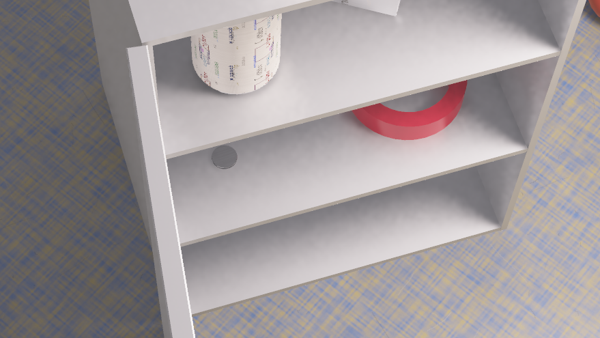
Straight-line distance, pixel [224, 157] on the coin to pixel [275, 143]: 4.6 centimeters.
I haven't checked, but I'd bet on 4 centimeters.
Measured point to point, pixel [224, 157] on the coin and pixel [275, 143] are 4.6 centimeters apart.
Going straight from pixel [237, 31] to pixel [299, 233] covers 41.9 centimeters.
